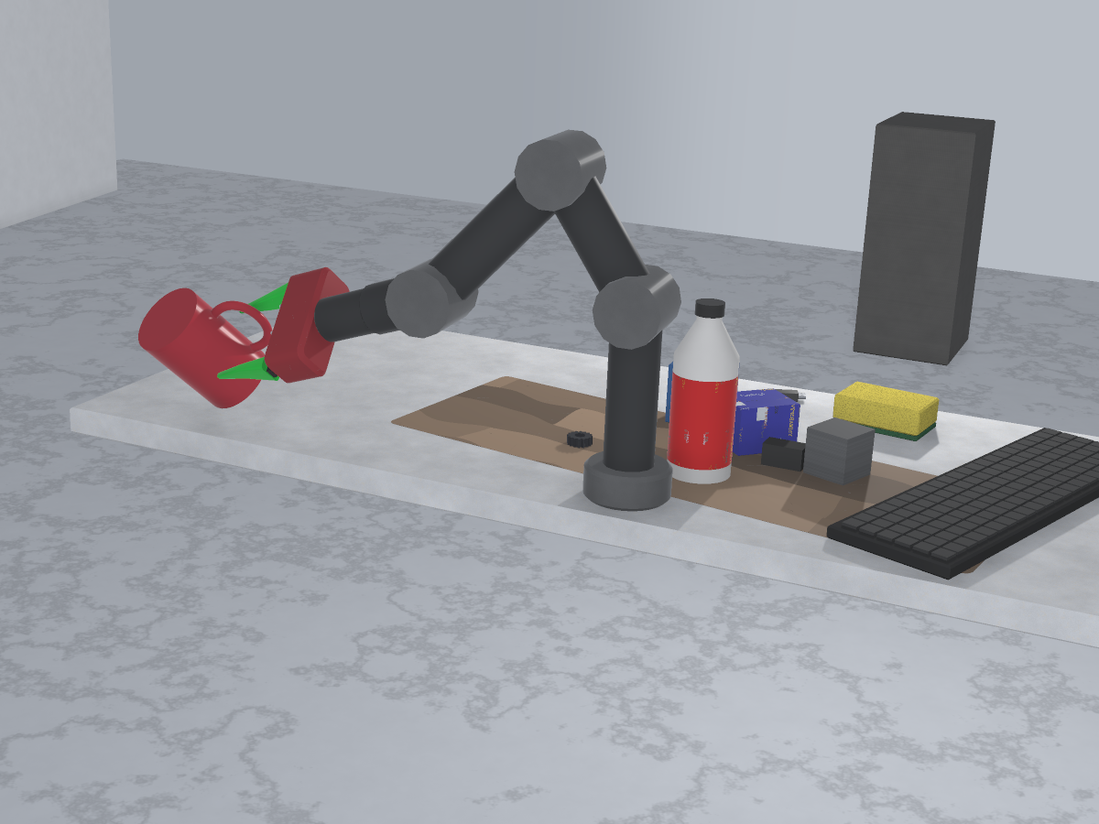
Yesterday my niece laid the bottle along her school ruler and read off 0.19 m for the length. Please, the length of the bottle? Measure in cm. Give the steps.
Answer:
Real size = 19.0 cm (given)
Answer: 19.0 cm
